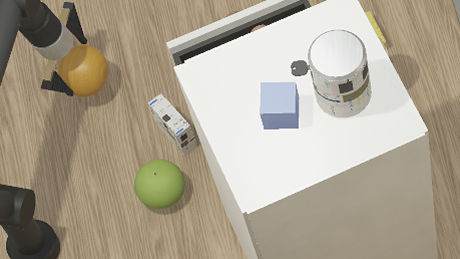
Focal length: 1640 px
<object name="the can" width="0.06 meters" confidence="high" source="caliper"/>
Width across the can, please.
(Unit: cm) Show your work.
Physical size = 6.0 cm, as given
There's nothing to calculate: the width is 6.0 cm.
